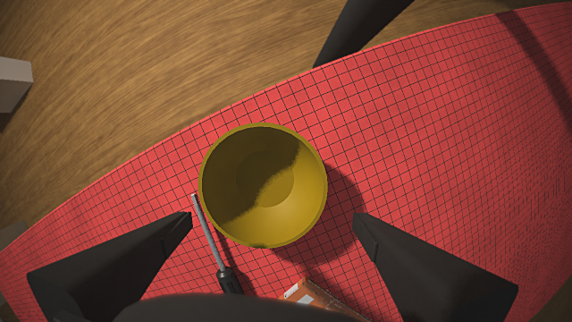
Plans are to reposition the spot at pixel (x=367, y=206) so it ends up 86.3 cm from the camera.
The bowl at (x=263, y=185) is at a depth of 21 cm.
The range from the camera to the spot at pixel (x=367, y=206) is 21.8 cm.
